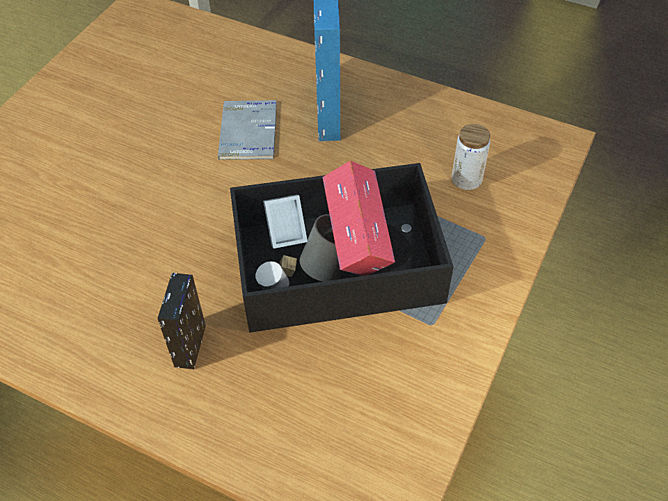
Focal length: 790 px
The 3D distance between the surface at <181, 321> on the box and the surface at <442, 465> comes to 50 cm.
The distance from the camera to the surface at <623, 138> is 264 cm.
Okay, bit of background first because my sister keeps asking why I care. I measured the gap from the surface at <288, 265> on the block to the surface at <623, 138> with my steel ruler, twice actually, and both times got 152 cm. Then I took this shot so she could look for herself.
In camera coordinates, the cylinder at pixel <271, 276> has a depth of 142 cm.
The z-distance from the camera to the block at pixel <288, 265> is 147 cm.
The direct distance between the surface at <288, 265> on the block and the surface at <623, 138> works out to 152 cm.
